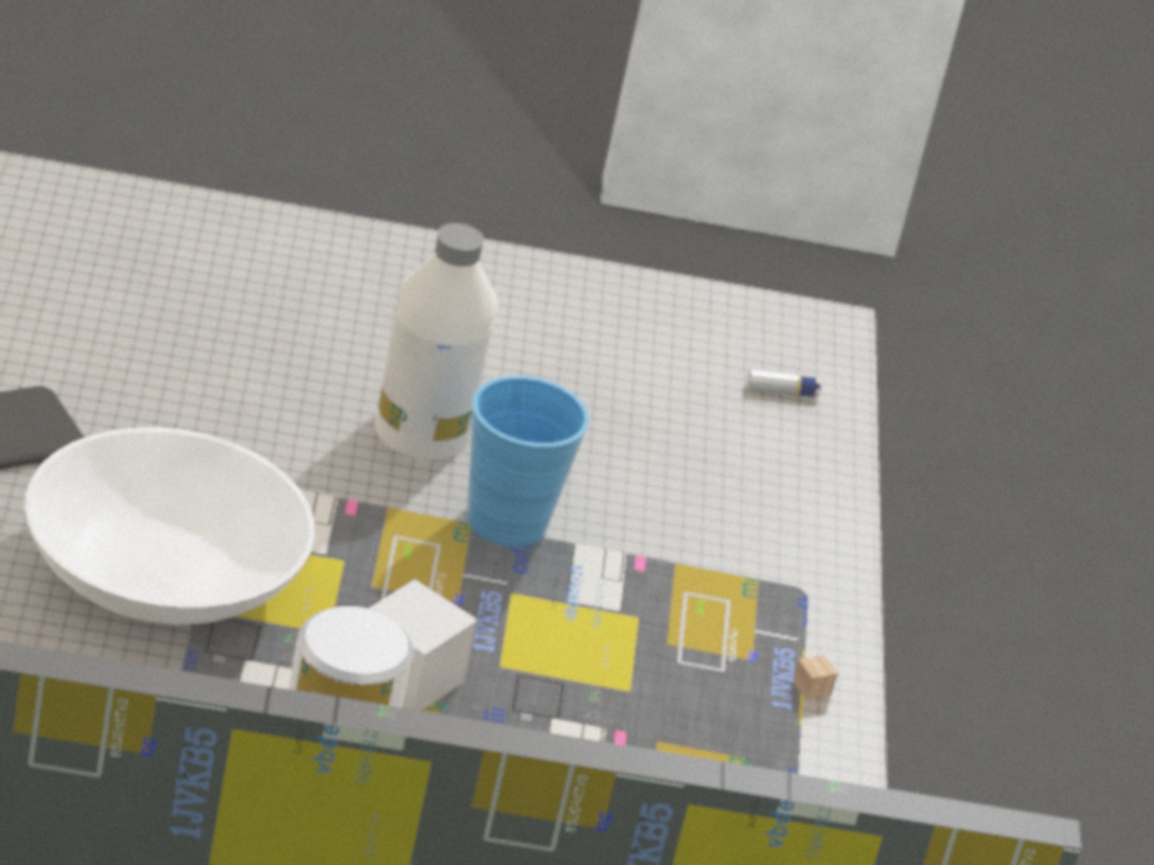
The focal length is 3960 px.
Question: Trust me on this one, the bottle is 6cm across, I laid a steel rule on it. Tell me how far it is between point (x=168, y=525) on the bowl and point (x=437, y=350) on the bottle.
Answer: 20cm

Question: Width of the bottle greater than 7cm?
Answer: No

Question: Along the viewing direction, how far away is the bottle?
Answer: 244cm

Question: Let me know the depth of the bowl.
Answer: 237cm

